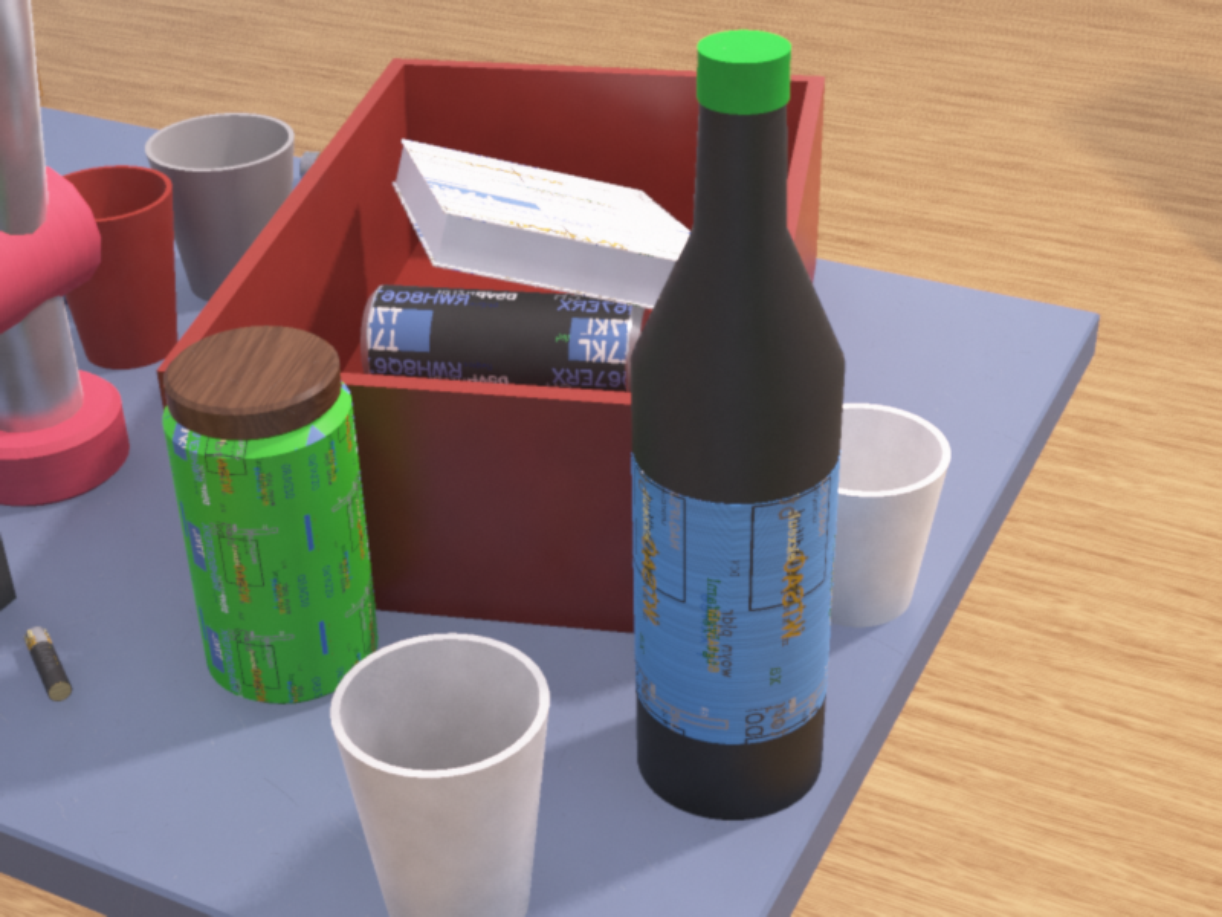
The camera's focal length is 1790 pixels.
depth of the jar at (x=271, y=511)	27.8 inches
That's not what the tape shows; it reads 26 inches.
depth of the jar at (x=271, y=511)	26 inches
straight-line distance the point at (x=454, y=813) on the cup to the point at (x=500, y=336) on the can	11 inches
